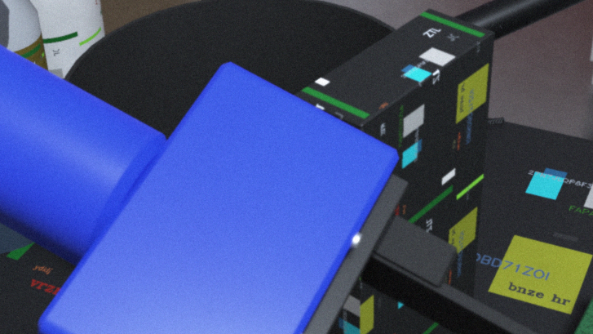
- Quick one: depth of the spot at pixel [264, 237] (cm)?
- 29.6 cm.
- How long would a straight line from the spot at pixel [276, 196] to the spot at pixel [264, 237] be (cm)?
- 1.3 cm.
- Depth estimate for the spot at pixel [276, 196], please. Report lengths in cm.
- 30.3 cm.
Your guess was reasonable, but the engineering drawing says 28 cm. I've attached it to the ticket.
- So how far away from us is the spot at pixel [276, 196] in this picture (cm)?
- 28 cm.
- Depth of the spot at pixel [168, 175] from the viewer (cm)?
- 27.7 cm.
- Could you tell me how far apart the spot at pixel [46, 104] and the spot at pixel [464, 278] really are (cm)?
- 29.1 cm.
